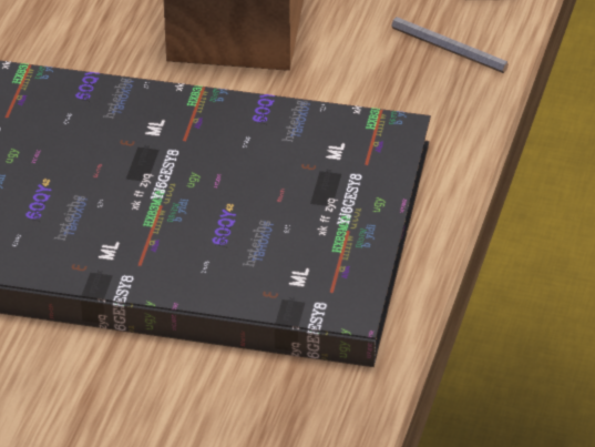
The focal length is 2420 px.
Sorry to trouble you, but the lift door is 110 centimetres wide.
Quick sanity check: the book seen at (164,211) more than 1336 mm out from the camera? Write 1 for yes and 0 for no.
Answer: 0
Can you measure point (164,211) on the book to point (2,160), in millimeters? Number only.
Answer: 68
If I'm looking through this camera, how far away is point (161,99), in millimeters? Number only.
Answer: 926
